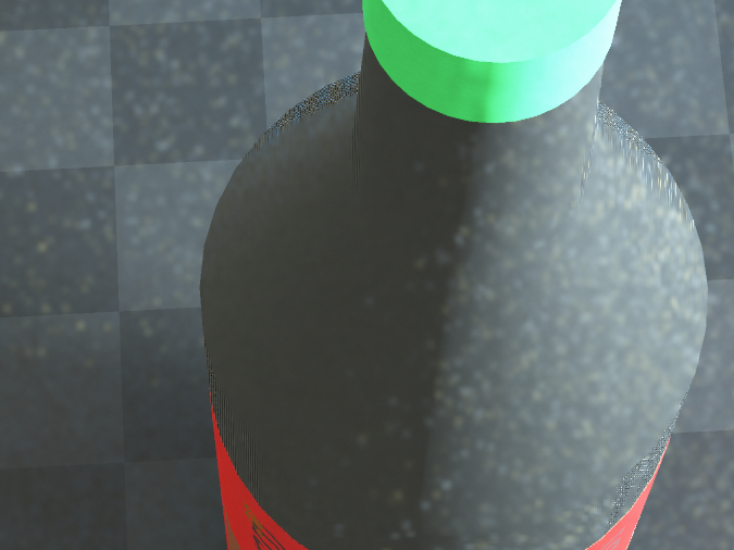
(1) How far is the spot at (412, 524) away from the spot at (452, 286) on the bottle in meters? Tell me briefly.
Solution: Around 0.051 m, point to point.
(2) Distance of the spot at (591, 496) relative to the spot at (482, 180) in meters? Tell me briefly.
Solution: Approximately 0.084 m.
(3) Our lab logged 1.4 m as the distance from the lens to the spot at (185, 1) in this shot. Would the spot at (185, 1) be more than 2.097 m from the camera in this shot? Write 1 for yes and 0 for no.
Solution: 0
